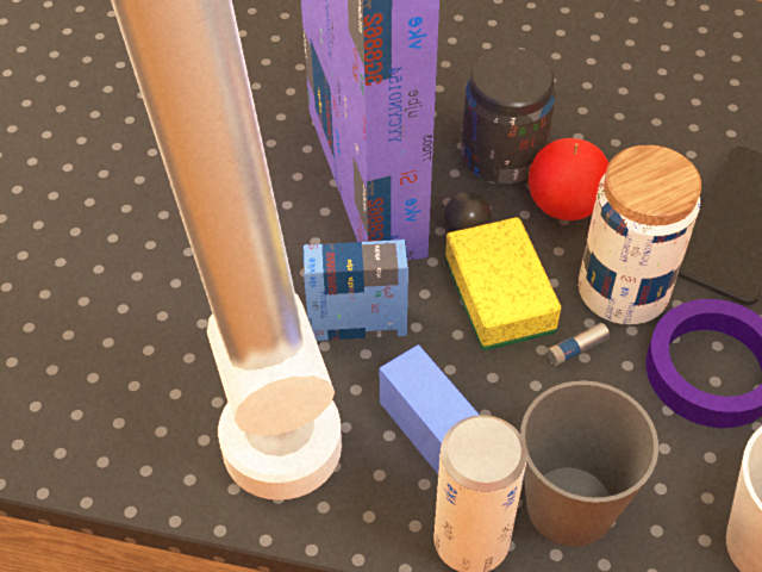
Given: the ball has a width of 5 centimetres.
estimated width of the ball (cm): 5
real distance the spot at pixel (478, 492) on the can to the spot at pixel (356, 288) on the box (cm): 30
